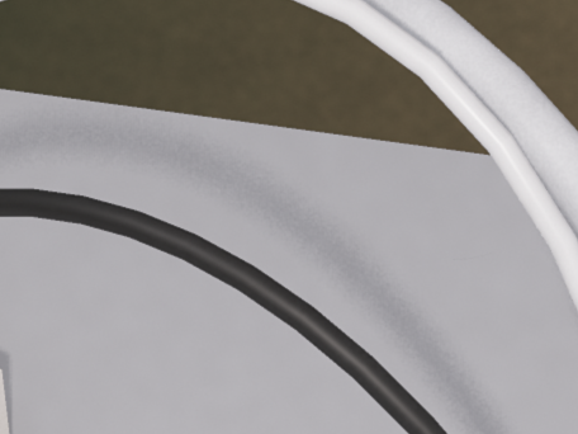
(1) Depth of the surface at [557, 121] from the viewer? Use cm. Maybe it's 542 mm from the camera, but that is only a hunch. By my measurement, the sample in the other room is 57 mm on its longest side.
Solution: 72.3 cm
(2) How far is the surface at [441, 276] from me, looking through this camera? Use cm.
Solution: 103.4 cm
